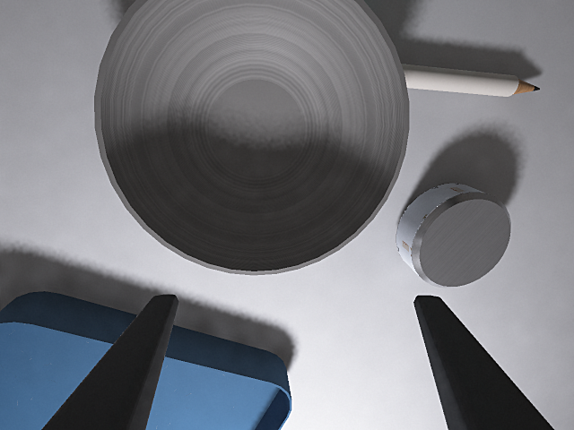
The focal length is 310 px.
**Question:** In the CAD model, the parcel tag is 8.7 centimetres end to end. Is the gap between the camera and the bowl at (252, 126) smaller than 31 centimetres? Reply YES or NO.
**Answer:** YES

